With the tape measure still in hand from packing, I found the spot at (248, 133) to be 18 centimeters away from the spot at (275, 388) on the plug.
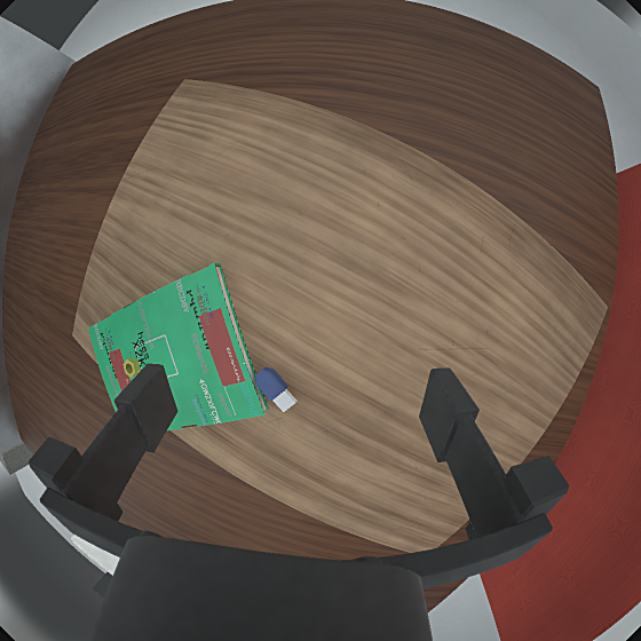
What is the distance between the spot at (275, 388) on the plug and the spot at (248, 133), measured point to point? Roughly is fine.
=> It comes to 18 centimeters.
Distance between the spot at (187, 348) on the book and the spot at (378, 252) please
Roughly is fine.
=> I get 14 centimeters.
